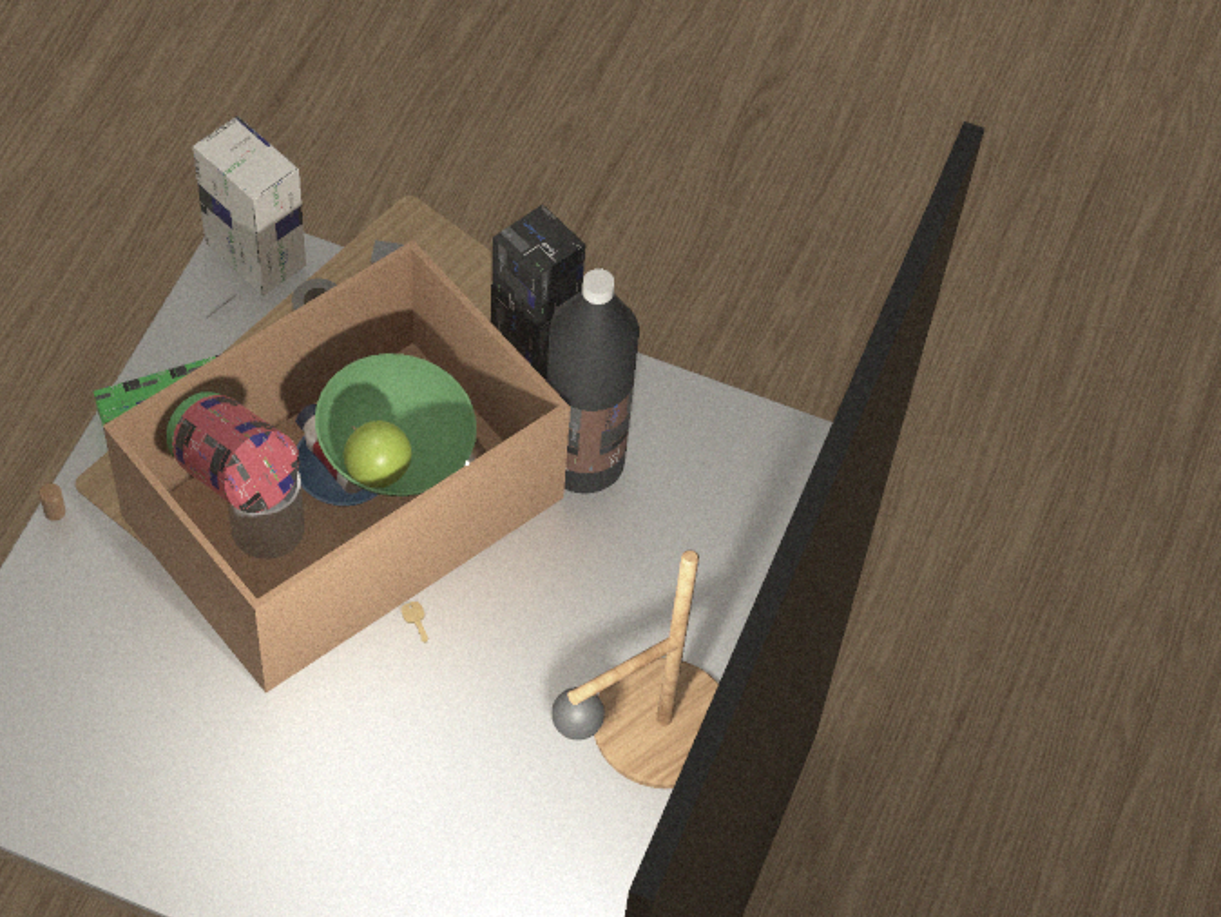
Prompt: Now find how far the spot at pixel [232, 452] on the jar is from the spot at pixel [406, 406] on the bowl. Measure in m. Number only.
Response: 0.24

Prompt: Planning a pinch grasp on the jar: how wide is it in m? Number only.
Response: 0.08

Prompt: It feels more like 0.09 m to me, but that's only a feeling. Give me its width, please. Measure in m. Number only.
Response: 0.08

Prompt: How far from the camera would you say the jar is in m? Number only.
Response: 2.45

